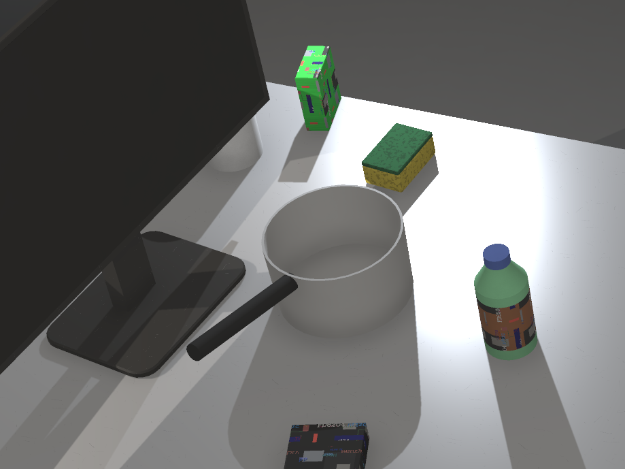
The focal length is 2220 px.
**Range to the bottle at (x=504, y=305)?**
2.48m, roughly.

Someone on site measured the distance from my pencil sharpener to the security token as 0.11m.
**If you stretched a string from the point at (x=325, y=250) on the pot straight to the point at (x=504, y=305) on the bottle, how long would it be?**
Roughly 0.32m.

